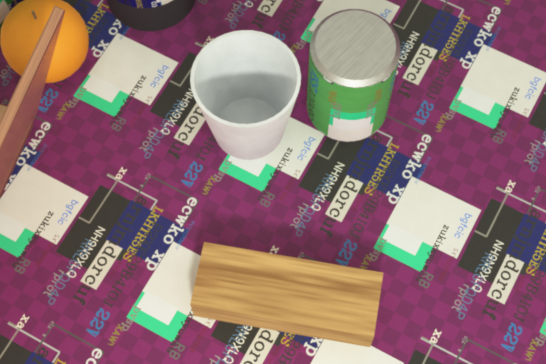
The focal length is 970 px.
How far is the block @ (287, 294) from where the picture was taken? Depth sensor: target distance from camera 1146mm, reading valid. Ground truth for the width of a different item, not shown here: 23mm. 1146mm
